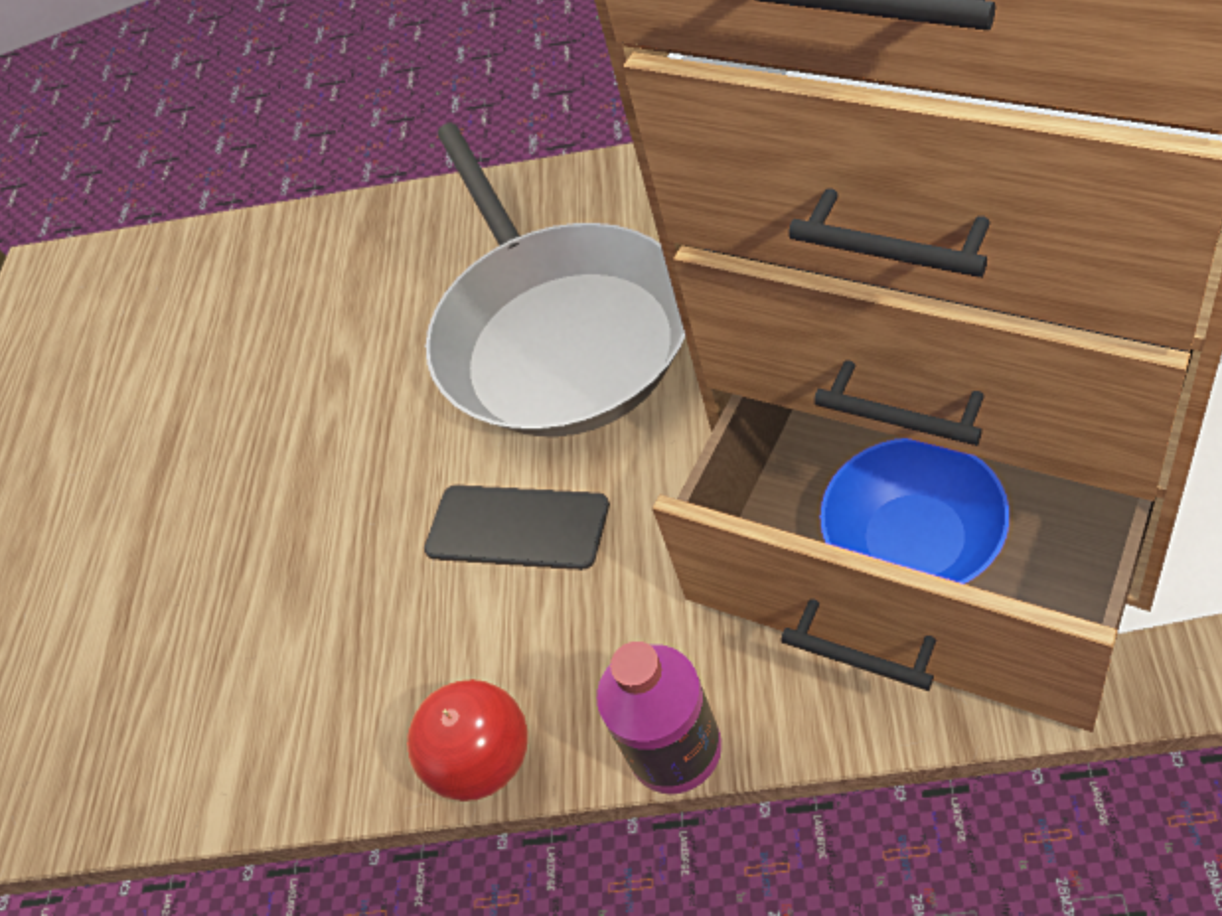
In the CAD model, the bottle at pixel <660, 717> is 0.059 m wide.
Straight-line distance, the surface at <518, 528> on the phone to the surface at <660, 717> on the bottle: 0.263 m.
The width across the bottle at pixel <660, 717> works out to 0.059 m.
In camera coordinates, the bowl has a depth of 0.871 m.
